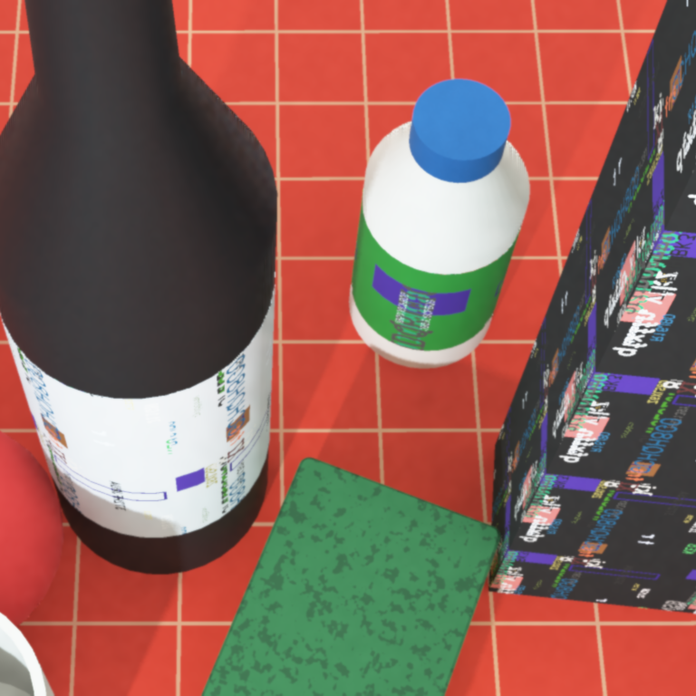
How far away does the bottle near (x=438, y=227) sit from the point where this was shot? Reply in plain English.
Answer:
Approximately 484mm.
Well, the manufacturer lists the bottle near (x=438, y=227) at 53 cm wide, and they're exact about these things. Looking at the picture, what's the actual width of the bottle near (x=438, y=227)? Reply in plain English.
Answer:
That 53 cm doesn't fit this picture. I'd estimate 53mm.
